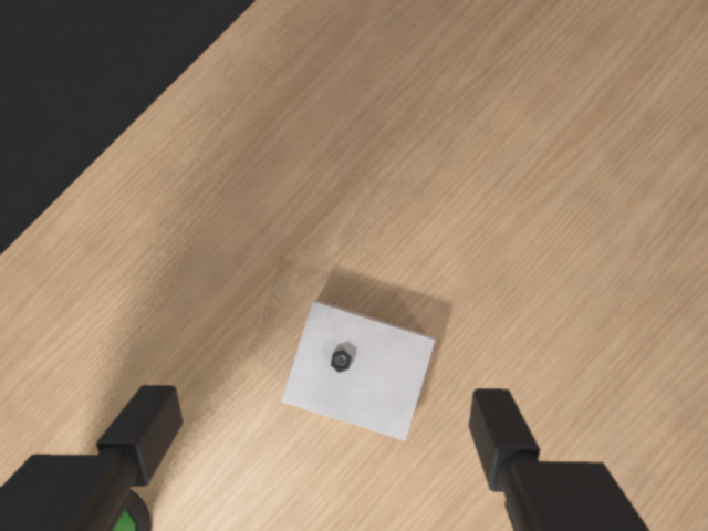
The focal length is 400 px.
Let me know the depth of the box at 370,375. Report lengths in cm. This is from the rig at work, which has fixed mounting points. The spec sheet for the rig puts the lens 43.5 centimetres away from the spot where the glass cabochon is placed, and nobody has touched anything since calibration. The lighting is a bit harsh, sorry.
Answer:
Around 39.5 centimetres.
